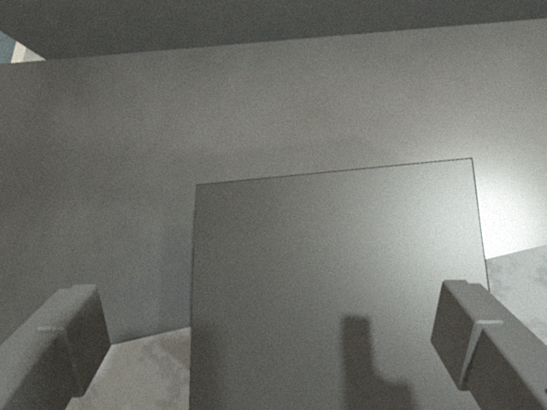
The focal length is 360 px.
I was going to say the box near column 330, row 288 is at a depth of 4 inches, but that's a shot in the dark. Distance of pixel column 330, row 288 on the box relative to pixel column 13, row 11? 24.3 inches.
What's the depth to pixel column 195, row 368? 8.3 inches.
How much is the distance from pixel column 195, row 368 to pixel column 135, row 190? 7.2 inches.
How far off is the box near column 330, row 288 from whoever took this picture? 7.8 inches.
